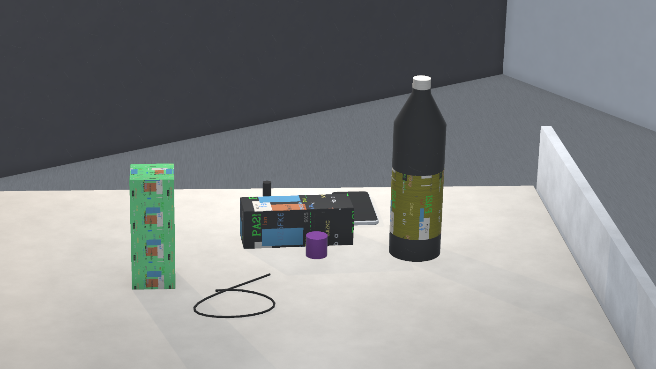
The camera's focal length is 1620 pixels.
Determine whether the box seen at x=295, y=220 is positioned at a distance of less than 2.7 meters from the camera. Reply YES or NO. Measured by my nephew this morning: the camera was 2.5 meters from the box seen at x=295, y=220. YES
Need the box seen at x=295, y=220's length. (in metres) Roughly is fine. It's 0.2 meters long.
